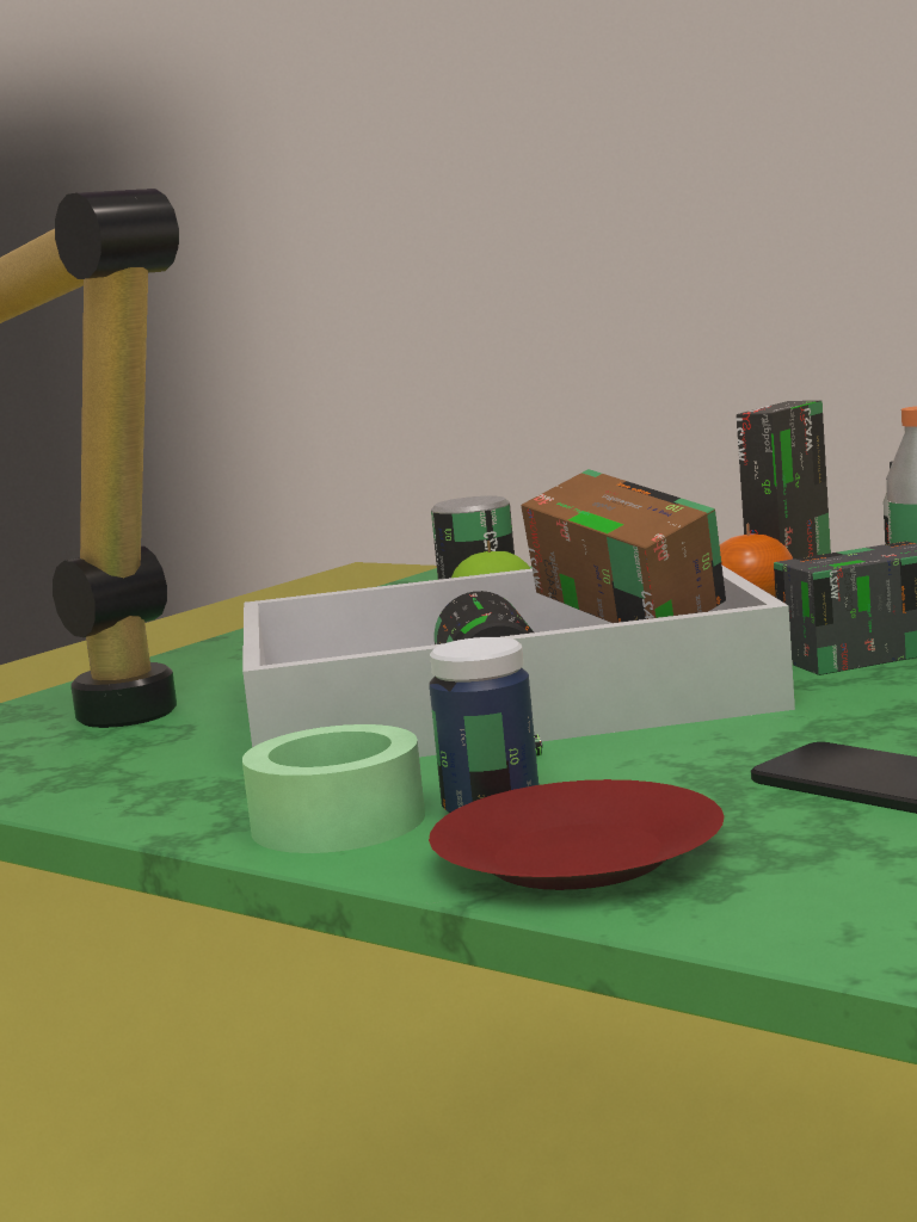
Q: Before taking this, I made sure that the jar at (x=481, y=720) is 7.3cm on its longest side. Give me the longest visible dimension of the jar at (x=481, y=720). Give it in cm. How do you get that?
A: Real size = 7.3 cm (your figure)
There's nothing to calculate: the length is 7.3 cm.
